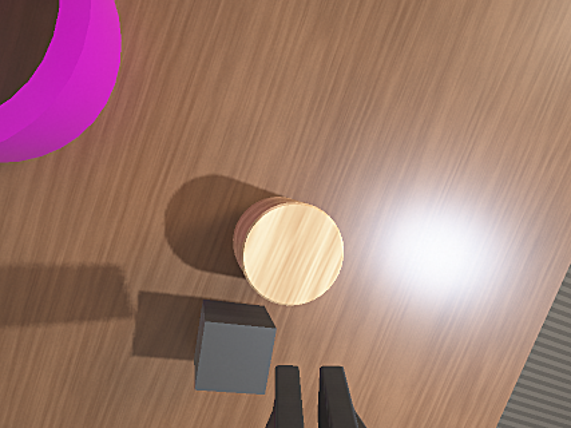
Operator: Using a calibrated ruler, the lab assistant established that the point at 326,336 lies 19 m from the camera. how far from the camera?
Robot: Roughly 18.8 centimeters. The 19 m figure must have the wrong number or unit.
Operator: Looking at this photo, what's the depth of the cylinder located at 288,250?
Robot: 14.8 centimeters.
